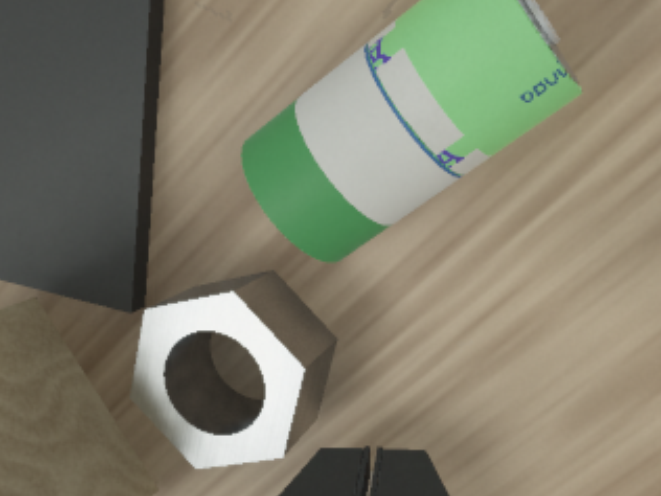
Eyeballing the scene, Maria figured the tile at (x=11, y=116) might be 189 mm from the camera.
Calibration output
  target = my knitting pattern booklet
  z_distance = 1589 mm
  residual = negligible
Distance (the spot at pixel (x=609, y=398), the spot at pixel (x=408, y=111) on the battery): 66 mm.
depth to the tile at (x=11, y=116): 162 mm.
